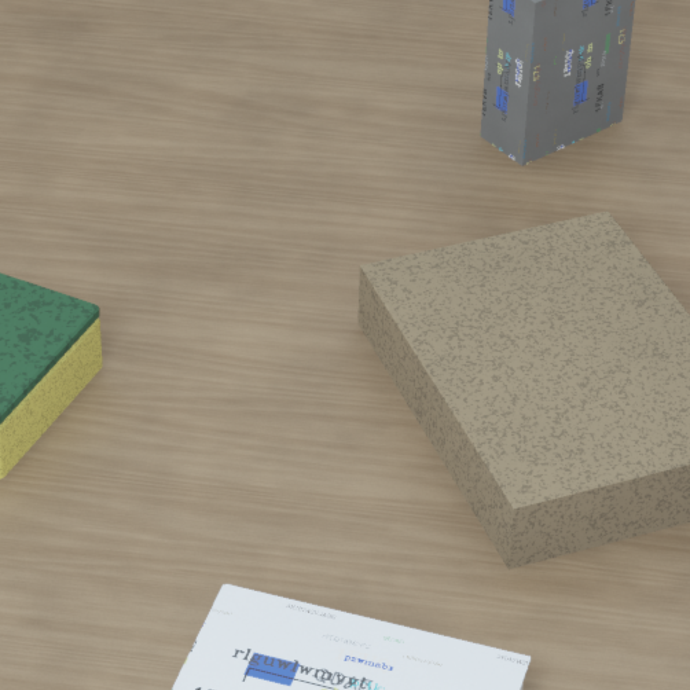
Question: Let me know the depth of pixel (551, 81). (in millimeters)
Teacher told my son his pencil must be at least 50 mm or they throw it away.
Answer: 1173 mm.

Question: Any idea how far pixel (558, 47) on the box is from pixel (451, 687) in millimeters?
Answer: 384 mm.

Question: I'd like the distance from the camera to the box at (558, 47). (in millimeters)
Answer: 1162 mm.

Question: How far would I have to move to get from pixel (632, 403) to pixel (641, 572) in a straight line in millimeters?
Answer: 73 mm.

